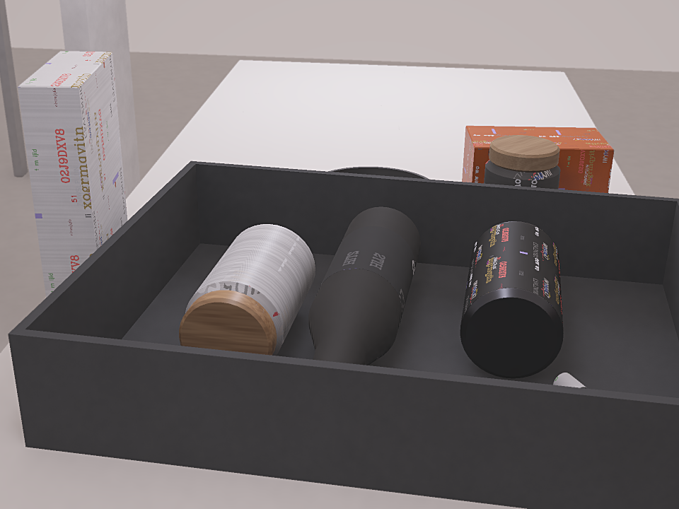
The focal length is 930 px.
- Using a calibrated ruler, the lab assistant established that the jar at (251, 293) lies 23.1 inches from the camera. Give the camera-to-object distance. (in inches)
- 23.1 inches
